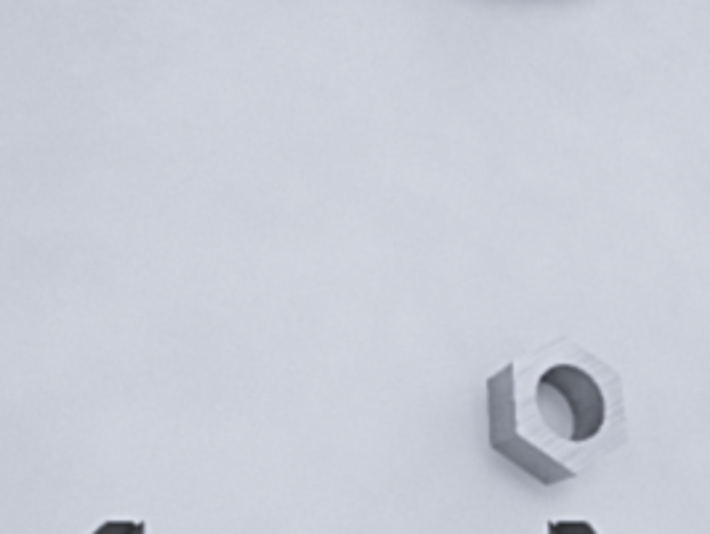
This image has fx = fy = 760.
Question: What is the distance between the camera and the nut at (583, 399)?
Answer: 24.9 cm

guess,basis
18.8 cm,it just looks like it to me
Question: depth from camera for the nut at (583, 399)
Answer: 24.9 cm

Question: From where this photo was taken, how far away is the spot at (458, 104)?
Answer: 29.9 cm

